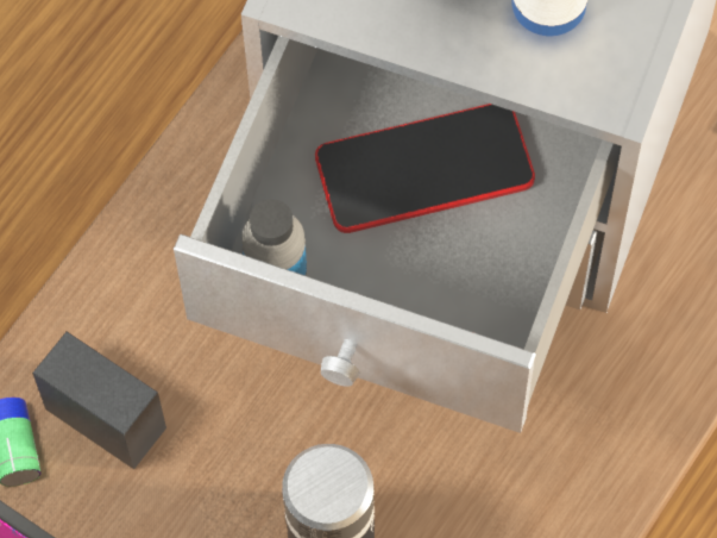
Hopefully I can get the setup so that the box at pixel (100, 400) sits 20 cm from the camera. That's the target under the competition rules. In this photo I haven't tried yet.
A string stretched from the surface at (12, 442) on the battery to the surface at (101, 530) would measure 10 cm.
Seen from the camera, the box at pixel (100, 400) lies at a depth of 183 cm.
